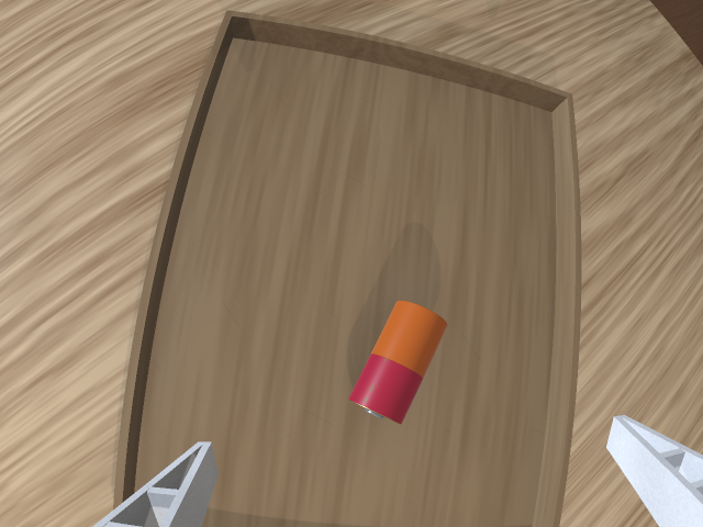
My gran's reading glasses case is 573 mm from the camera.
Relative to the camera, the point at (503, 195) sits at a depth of 250 mm.
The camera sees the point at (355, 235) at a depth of 230 mm.
